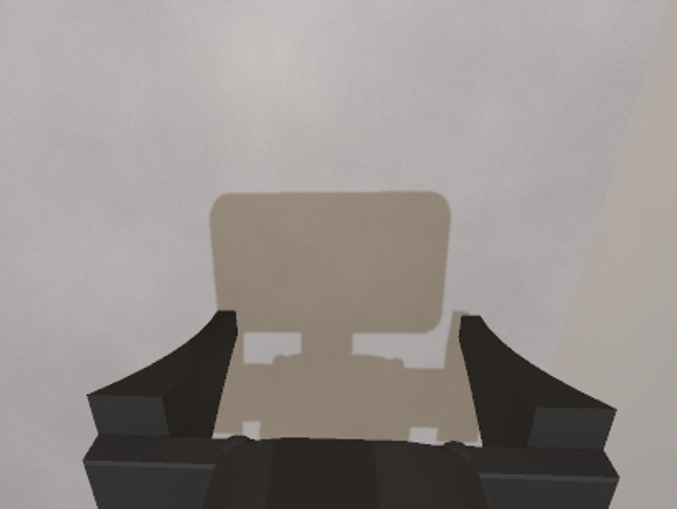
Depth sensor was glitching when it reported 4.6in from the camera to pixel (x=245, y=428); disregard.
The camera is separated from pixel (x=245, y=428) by 6.2in.
